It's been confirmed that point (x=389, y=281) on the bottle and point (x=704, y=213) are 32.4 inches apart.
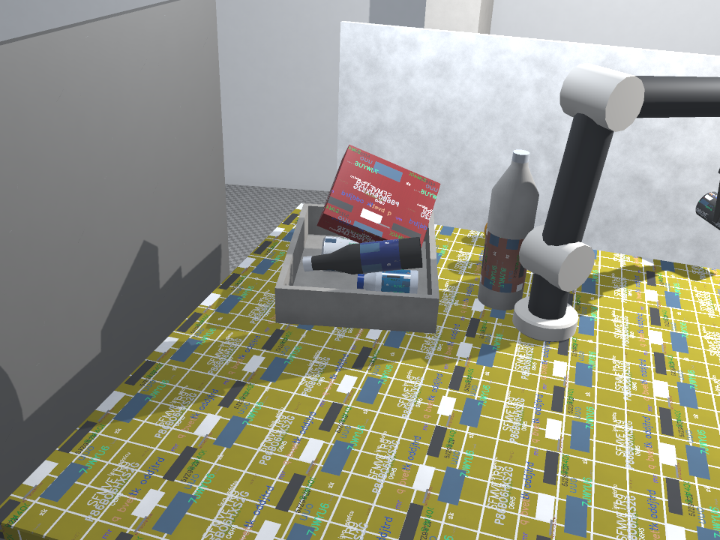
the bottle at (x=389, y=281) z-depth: 62.5 inches
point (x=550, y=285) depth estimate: 57.7 inches
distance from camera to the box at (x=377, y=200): 64.7 inches
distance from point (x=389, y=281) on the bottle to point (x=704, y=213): 32.4 inches
